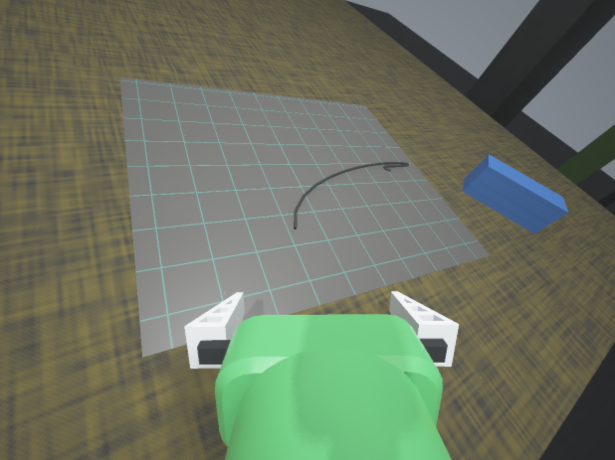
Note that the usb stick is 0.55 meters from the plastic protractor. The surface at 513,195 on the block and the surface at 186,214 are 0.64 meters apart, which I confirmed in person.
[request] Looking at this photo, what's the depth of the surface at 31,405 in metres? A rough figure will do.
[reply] 0.21
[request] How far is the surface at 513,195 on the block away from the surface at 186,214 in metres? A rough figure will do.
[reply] 0.64
